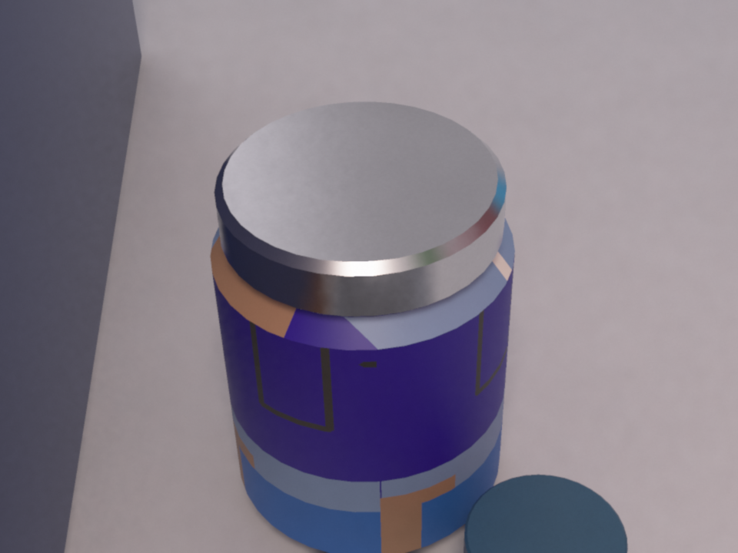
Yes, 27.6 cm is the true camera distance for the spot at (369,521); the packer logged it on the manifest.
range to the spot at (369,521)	27.6 cm.
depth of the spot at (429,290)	23.8 cm.
